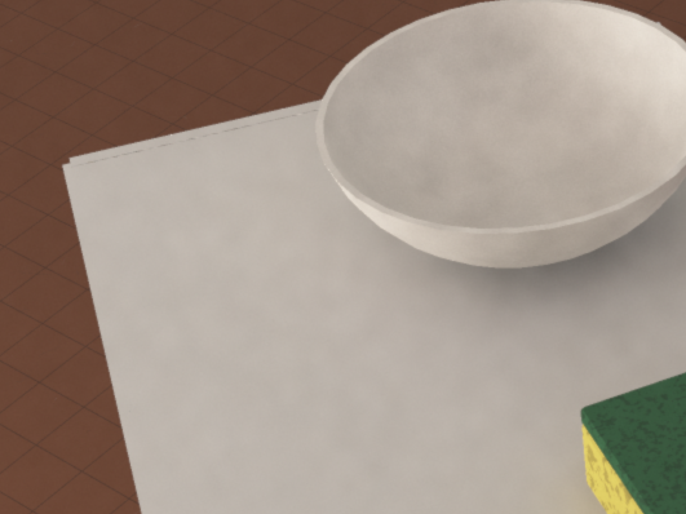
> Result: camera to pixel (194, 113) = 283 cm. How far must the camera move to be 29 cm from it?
That would be 254 cm.
